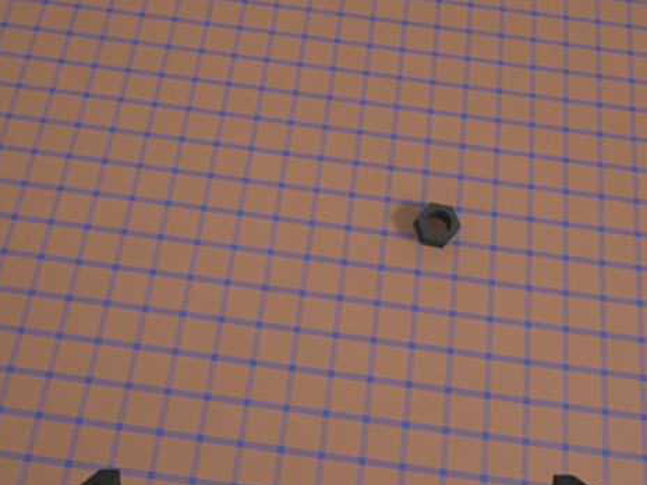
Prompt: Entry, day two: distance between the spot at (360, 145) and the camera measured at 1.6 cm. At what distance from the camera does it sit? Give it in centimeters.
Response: That 1.6 cm doesn't fit this picture. I'd estimate 34.8 cm.

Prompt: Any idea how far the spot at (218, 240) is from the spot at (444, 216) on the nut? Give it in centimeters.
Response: approx 11.3 cm

